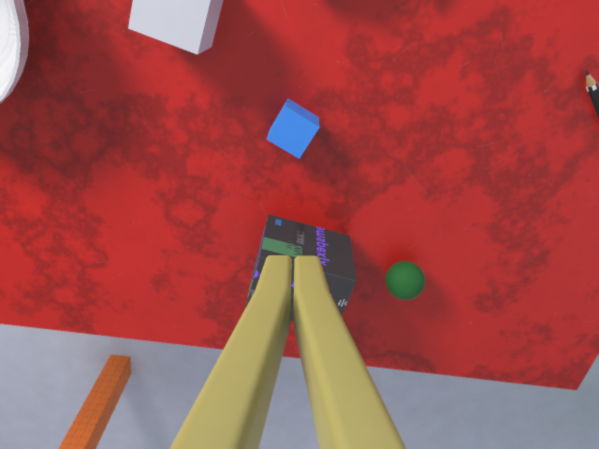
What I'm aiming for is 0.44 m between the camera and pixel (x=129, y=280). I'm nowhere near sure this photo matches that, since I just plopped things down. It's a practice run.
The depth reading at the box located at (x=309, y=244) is 0.445 m.
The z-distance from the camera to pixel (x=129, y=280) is 0.524 m.
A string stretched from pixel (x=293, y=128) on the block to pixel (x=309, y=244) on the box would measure 0.117 m.
